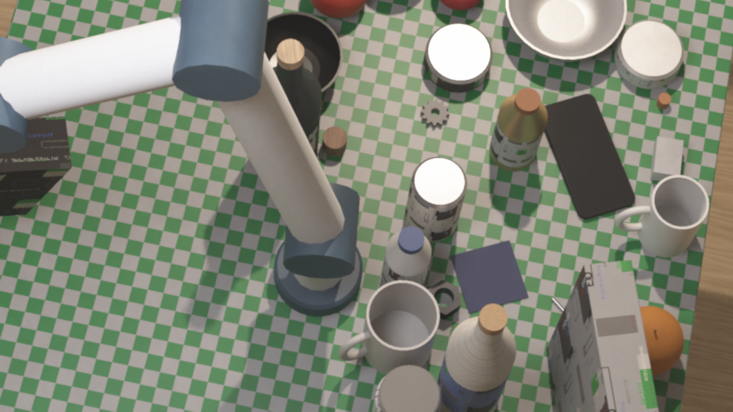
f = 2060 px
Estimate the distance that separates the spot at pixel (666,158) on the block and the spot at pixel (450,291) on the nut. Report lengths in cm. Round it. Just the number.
32
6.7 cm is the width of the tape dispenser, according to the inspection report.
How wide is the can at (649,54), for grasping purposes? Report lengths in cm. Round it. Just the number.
8
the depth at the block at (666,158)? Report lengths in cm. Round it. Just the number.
256
